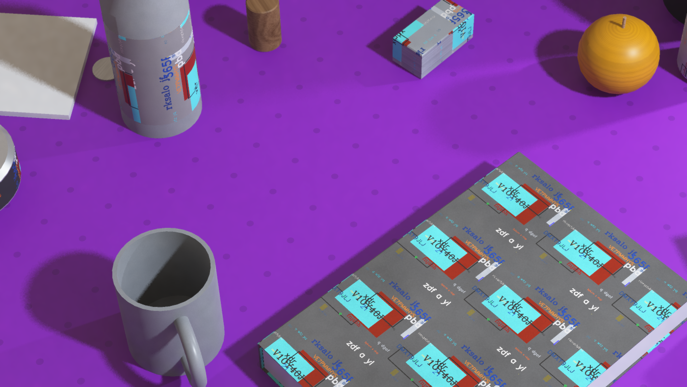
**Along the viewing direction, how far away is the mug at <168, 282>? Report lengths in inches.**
41.4 inches

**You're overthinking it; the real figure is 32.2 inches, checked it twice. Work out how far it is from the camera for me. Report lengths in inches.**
32.2 inches

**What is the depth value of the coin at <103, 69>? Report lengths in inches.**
37 inches

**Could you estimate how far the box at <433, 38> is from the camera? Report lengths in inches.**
36.4 inches

